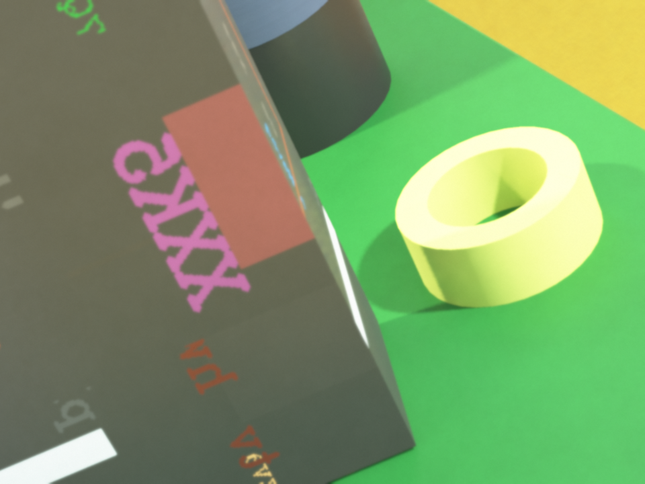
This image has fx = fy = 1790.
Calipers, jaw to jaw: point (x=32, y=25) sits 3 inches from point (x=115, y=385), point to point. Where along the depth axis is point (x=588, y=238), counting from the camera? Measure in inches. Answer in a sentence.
Point (x=588, y=238) has a depth from the camera of 15 inches.
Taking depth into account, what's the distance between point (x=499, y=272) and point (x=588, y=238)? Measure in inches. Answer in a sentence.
Measured point to point, point (x=499, y=272) and point (x=588, y=238) are 1 inch apart.
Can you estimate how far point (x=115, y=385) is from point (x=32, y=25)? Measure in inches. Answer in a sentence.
In the real scene, point (x=32, y=25) and point (x=115, y=385) are separated by 3 inches, point to point.
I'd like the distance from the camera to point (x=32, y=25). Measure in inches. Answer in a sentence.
Point (x=32, y=25) is at a depth of 12 inches.
